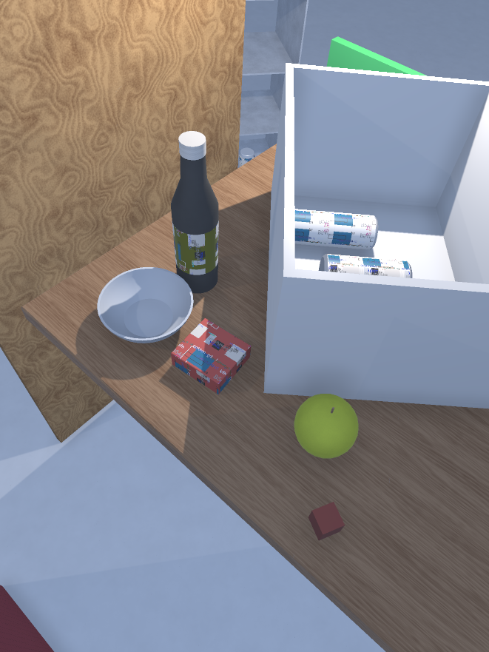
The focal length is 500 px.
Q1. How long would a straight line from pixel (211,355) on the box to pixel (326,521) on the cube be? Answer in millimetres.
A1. 237

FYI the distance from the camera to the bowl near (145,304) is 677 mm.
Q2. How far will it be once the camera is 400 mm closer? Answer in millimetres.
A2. 277

